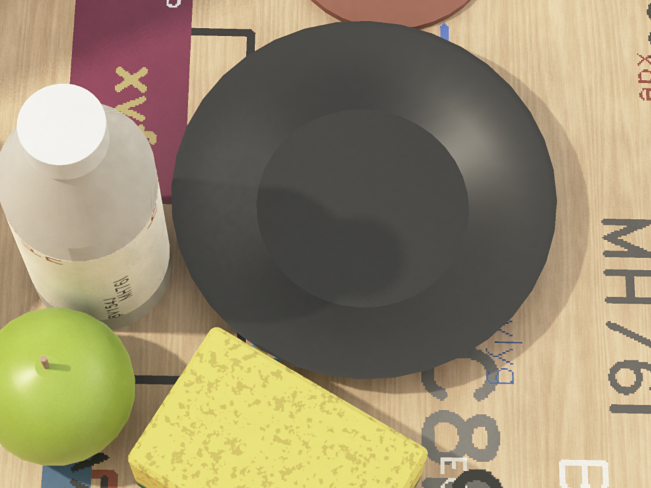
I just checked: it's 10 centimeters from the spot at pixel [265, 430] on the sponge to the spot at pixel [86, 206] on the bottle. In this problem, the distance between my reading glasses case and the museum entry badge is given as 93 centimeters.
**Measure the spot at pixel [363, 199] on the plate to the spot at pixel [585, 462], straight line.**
12.4 centimeters.

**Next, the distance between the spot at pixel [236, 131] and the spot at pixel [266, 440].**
12.5 centimeters.

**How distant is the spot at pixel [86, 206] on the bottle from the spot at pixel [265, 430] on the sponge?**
10 centimeters.

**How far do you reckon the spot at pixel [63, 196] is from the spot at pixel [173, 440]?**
9.6 centimeters.

